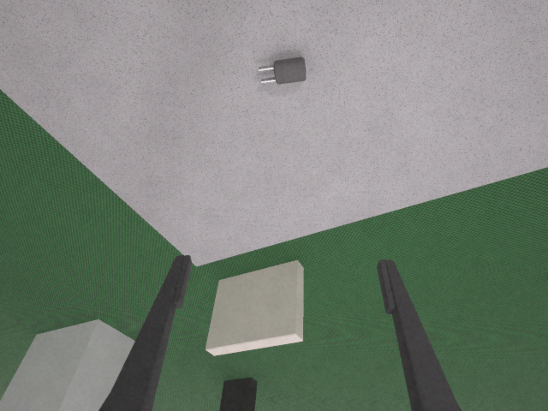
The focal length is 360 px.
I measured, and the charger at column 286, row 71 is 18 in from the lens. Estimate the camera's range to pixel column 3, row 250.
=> ~89.8 in
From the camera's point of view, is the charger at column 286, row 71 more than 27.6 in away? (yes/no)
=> no
